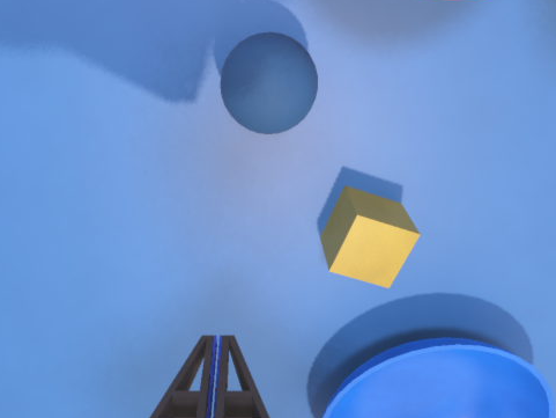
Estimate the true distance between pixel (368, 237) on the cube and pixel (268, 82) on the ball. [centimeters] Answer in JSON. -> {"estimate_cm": 8.6}
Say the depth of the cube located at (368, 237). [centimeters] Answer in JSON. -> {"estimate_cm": 23.9}
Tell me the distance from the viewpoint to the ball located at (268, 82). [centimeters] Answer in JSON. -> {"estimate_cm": 19.6}
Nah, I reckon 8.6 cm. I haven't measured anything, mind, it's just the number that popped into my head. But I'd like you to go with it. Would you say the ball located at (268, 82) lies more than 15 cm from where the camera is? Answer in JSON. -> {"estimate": true}
